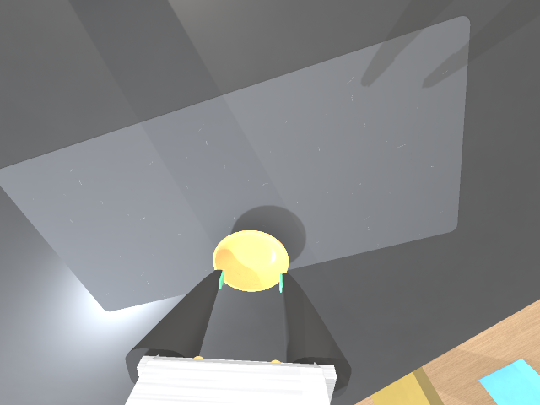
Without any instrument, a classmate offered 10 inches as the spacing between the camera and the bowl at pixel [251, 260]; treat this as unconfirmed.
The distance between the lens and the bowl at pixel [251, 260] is 12 inches.
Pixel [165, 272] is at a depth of 13 inches.
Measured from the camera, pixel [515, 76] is 9 inches away.
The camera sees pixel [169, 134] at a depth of 10 inches.
